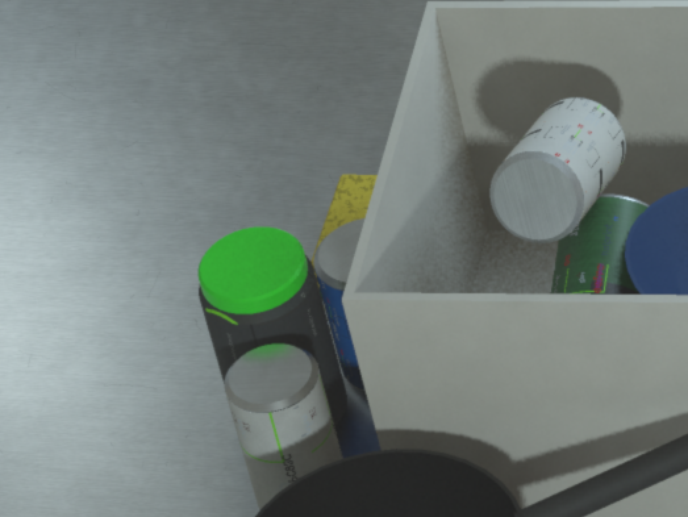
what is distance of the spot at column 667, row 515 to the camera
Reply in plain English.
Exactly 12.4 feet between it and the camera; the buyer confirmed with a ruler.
You said it's 12.4 feet.

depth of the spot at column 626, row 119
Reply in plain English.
The camera is 12.9 feet from the spot at column 626, row 119.

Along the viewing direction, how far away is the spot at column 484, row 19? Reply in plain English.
Depth: 12.8 feet.

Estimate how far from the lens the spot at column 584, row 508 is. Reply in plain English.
The depth is 12 feet.

